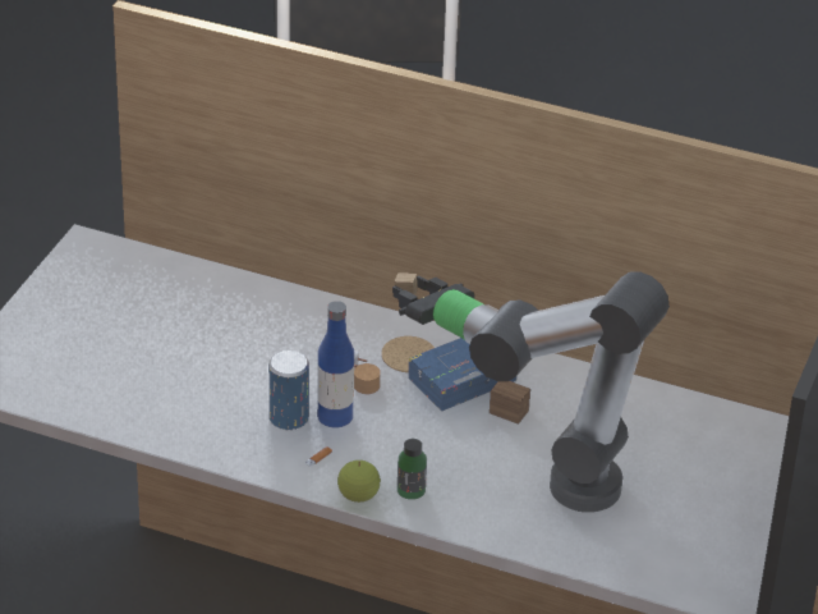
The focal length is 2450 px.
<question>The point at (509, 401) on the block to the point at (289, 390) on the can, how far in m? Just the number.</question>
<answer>0.37</answer>
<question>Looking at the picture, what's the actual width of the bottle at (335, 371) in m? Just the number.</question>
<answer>0.06</answer>
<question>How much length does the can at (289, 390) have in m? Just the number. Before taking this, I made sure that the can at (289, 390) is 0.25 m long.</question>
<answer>0.25</answer>
